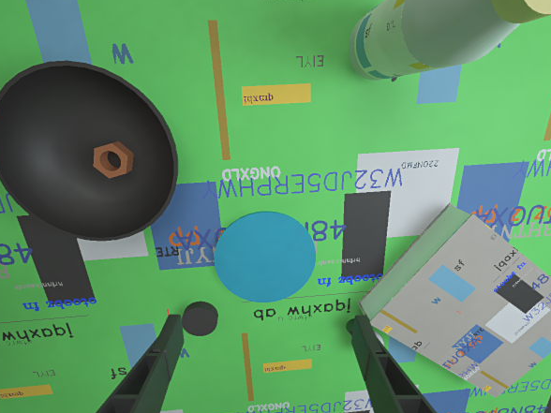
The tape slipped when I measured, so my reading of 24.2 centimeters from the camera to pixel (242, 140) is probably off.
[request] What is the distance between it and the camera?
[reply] It's roughly 26 centimeters from the lens.
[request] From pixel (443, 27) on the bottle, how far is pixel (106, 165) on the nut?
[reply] approx 25 centimeters
